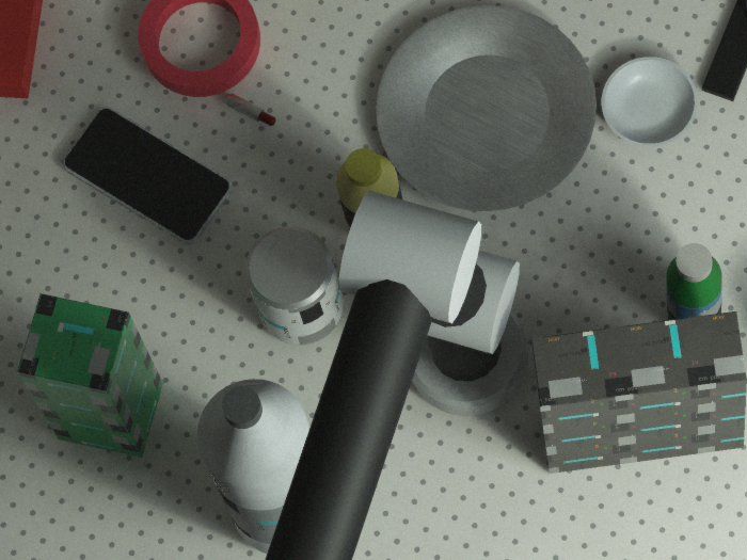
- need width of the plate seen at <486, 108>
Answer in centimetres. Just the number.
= 19
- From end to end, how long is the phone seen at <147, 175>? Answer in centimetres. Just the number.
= 14
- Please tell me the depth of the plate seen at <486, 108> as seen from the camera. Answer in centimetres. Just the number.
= 322
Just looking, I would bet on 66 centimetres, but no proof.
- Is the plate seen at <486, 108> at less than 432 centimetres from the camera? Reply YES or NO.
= YES
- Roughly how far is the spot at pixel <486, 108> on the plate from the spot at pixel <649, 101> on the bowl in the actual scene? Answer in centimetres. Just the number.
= 15
